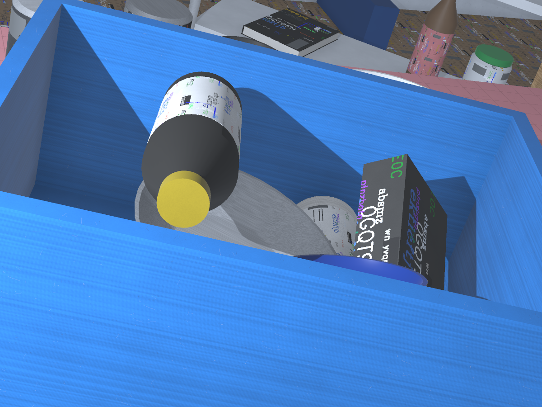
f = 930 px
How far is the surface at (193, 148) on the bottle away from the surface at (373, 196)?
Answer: Approx. 7 inches
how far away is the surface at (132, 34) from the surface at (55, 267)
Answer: Approx. 11 inches
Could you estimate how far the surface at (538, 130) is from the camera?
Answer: Approx. 48 inches
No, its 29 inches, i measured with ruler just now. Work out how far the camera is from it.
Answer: 29 inches
